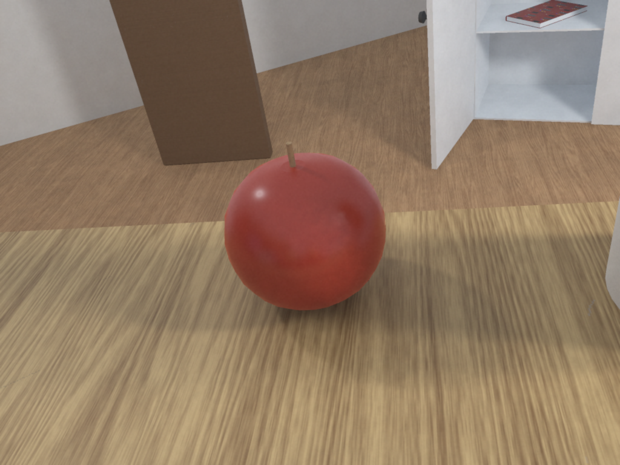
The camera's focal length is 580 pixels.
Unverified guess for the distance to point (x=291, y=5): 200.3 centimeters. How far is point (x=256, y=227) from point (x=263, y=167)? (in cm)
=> around 3.1 centimeters
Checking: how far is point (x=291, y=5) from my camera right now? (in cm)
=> around 228.6 centimeters
